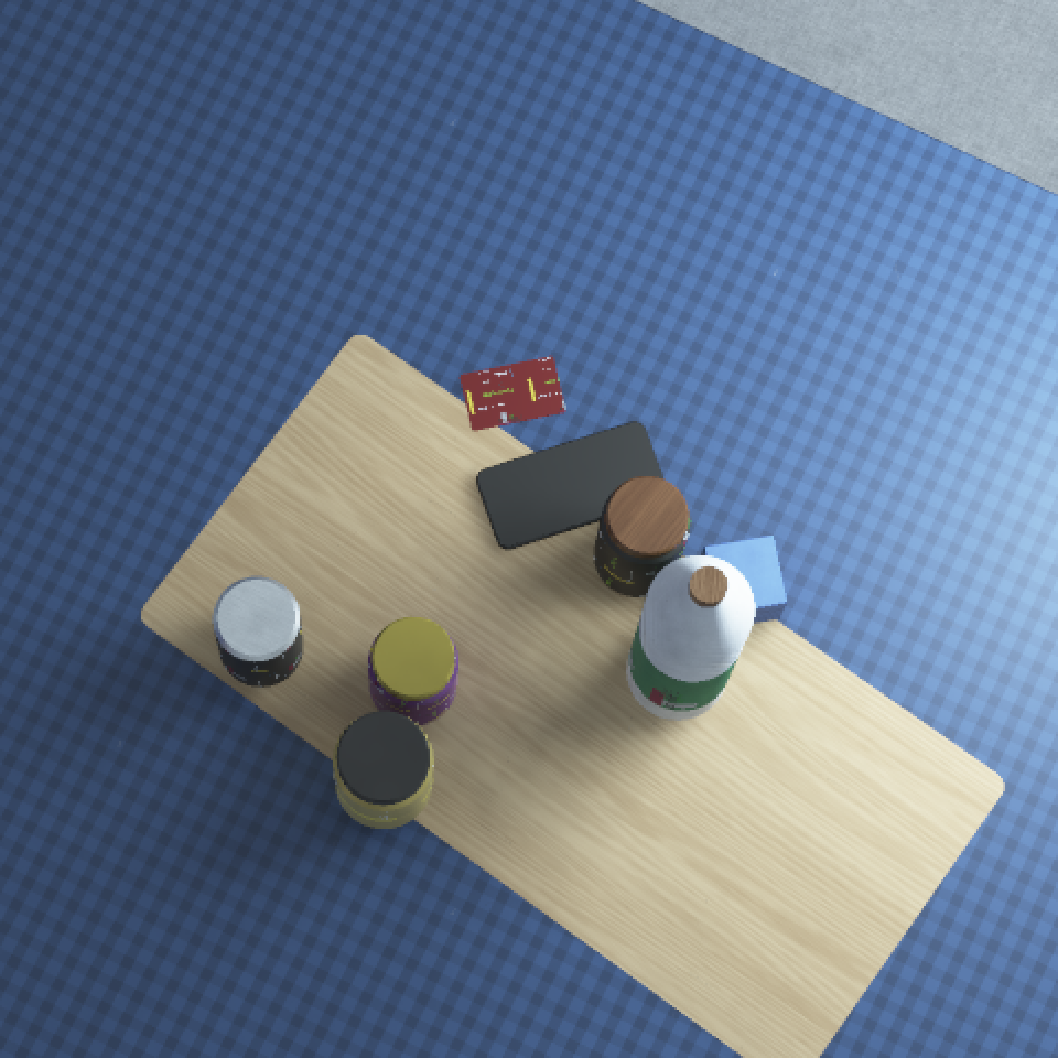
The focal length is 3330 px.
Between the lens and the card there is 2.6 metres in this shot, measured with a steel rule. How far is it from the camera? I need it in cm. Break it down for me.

Distance from the camera = 260.0 cm (your figure)
Answer: 260.0 cm
